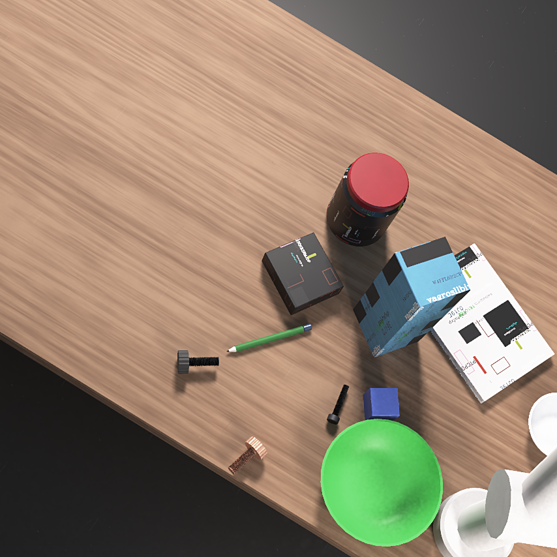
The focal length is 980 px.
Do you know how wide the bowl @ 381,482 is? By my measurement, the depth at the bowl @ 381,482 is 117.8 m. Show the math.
117.8 m can't be right, so I'll go by the picture.
Distance from the camera ≈ 117.8 cm
Endpoints: (321, 482), (442, 482)
Size in pixels = 442 − 321 = 121 px
Actual size = distance from the camera × size in pixels ÷ focal length = 117.8 × 121 ÷ 980 = 14.5 cm
